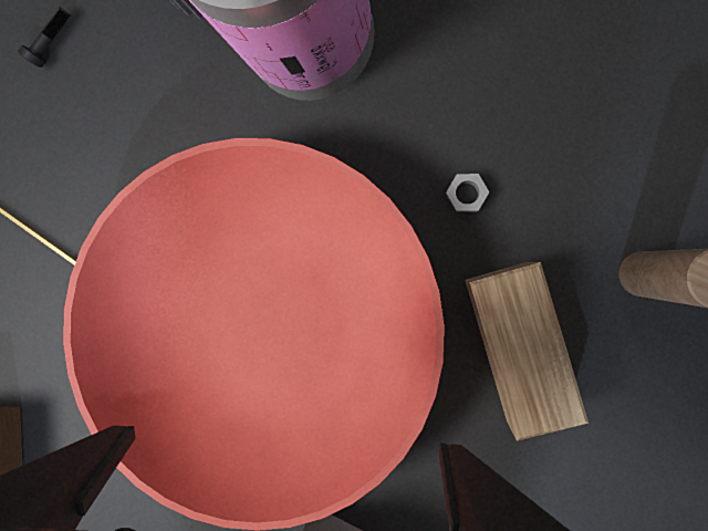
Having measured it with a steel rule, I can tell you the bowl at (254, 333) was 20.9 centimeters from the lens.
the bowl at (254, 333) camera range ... 20.9 centimeters
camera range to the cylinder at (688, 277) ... 14 centimeters
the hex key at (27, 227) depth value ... 22.3 centimeters
